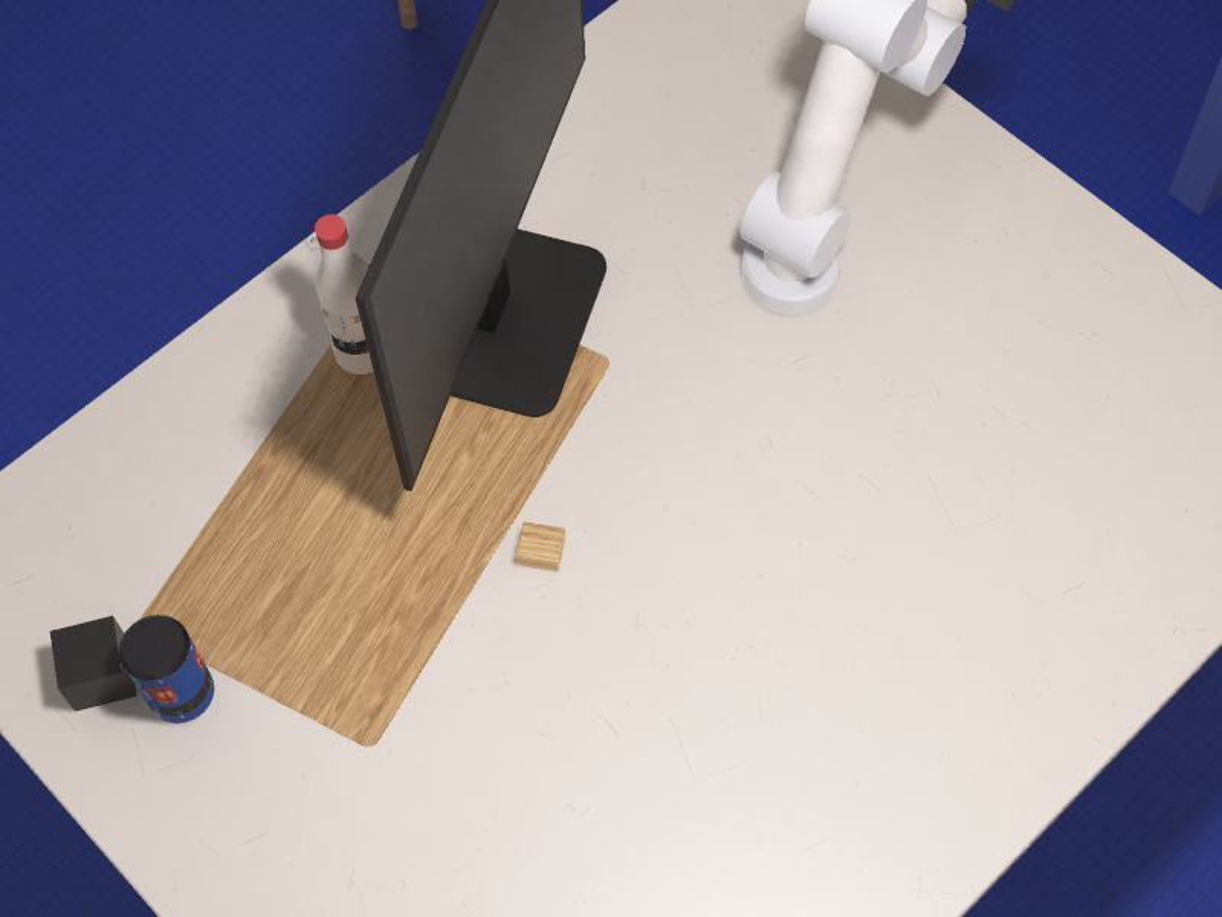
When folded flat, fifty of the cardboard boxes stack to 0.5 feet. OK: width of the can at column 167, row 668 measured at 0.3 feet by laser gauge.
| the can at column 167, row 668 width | 0.3 feet |
